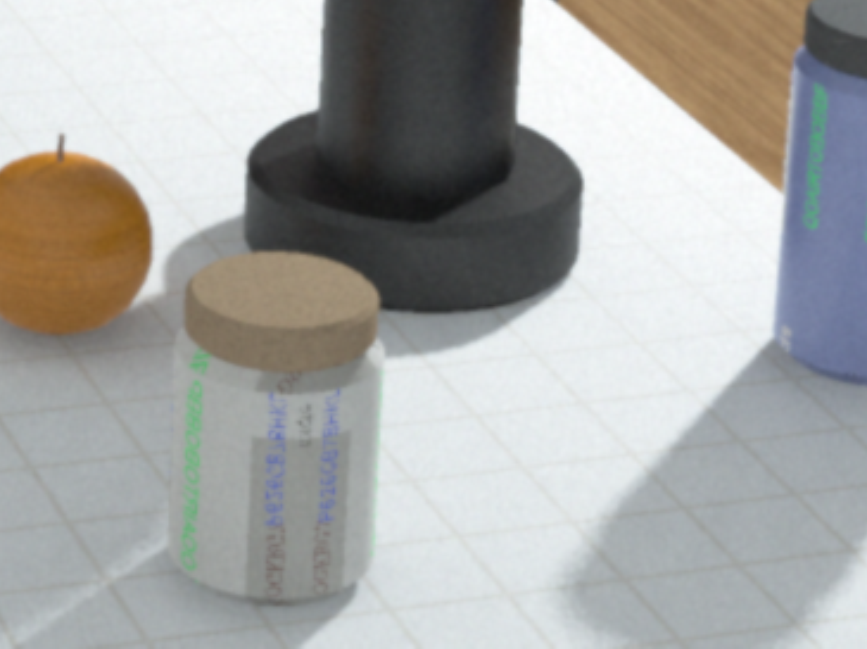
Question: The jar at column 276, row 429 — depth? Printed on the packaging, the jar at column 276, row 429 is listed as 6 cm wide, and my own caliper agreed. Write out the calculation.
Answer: Actual size = 6.0 cm (as stated)
Edge pixels: (171, 425), (378, 432)
Size in the image = √((378 − 171)² + (432 − 425)²) = 207 px
Focal length ≈ 4270 px
Depth = focal length × actual size / size in the image = 4270 × 6.0 / 207 = 123.8 cm
